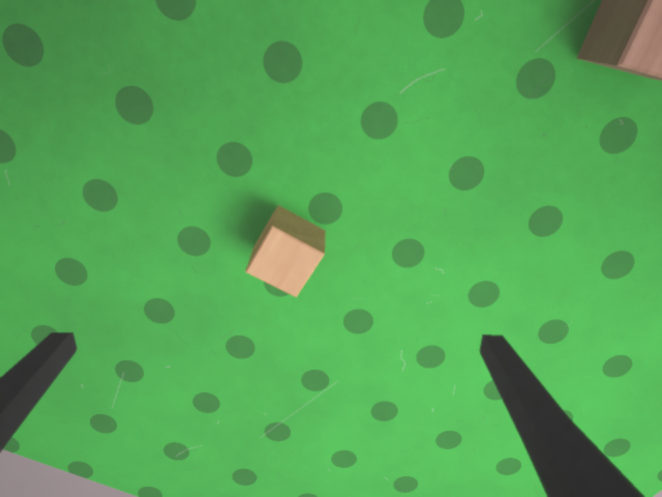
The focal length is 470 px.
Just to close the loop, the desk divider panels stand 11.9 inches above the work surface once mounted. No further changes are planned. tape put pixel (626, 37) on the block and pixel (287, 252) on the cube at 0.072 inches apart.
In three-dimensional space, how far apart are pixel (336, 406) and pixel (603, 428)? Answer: 6 inches
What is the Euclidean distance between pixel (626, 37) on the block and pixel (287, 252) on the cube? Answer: About 5.5 inches, going by the photo. Is 0.072 inches a typo?
